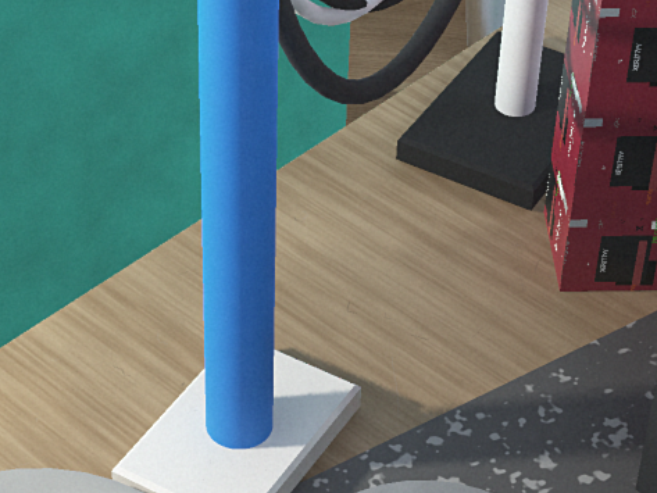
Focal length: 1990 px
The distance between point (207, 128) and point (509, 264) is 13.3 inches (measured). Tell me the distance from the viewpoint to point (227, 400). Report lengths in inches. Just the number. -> 41
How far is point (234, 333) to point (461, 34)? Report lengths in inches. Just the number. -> 54.6
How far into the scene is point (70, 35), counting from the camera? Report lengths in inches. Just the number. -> 56.7
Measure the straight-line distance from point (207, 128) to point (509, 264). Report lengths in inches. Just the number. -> 13.3
